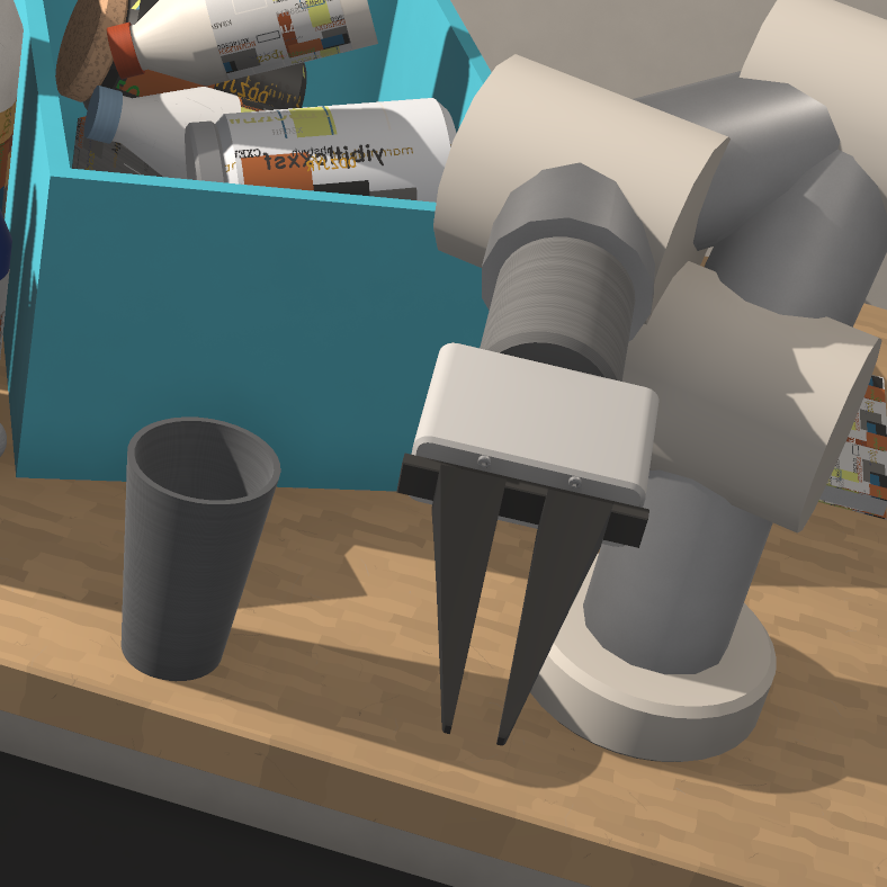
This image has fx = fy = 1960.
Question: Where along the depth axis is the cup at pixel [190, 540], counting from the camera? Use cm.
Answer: 83.8 cm

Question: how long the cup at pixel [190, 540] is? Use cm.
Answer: 11.8 cm

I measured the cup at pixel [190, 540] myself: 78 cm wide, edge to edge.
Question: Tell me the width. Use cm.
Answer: Roughly 5.6 cm. The 78 cm figure must have the wrong number or unit.

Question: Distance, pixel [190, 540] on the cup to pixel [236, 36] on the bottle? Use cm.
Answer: 38 cm

